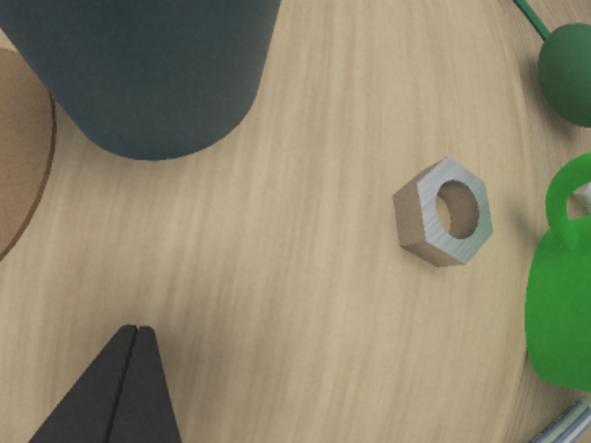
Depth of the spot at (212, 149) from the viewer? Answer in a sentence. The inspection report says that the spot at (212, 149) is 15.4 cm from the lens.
I'll go with the given 15.4 cm.

